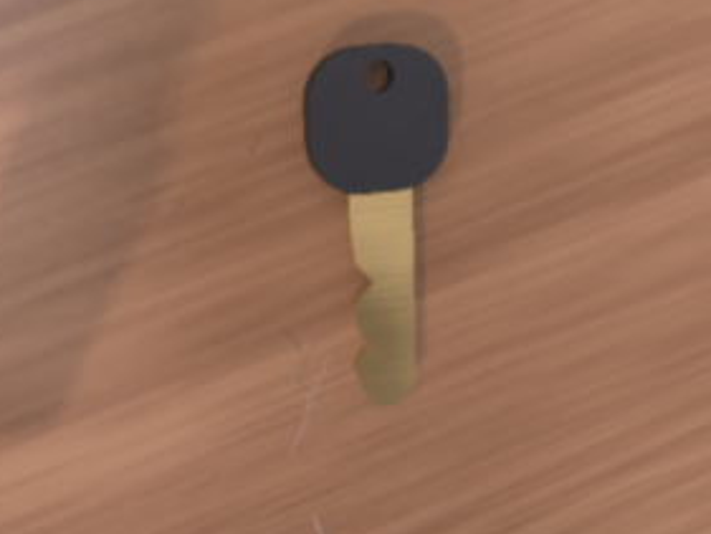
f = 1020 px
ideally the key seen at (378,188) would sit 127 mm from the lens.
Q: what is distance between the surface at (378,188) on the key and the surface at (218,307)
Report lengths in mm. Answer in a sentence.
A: It's about 25 mm.
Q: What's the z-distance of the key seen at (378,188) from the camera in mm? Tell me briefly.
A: 130 mm, roughly.
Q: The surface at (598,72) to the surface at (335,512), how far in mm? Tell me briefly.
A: approx 69 mm
